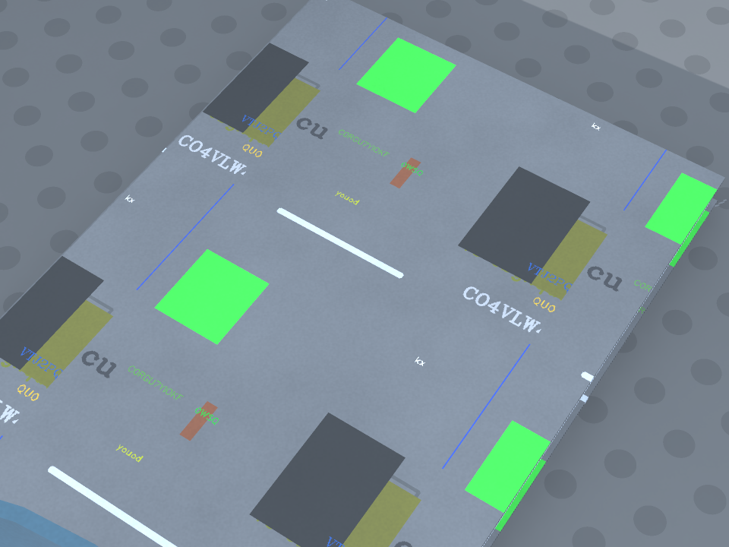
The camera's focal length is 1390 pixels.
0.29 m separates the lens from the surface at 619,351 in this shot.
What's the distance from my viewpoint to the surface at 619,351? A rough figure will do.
0.29 m
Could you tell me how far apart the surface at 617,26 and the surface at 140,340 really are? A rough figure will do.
0.15 m
